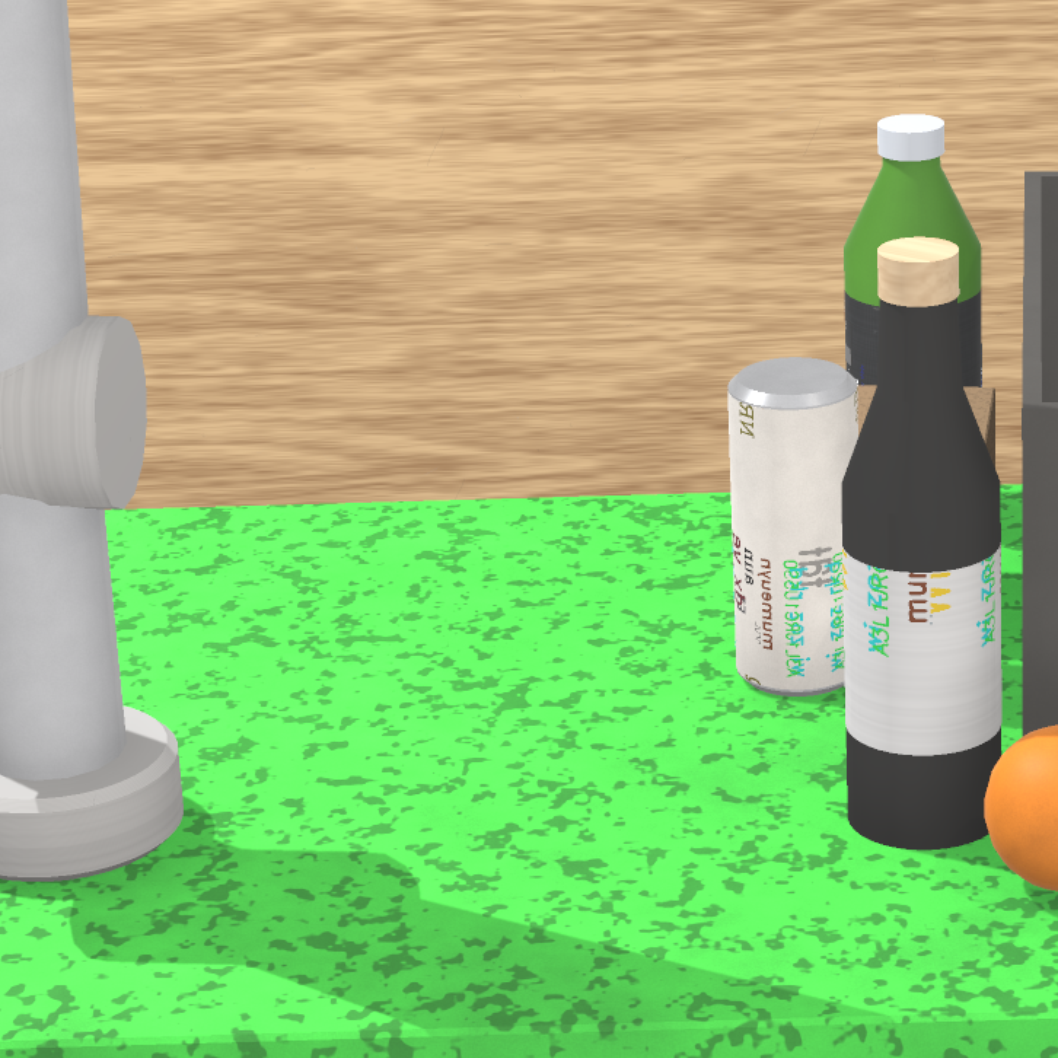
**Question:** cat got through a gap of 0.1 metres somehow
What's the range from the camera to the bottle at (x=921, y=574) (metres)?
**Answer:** 1.4 metres from the camera.

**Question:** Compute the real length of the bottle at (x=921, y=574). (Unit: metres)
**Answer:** I make the bottle at (x=921, y=574) about 0.24 metres.

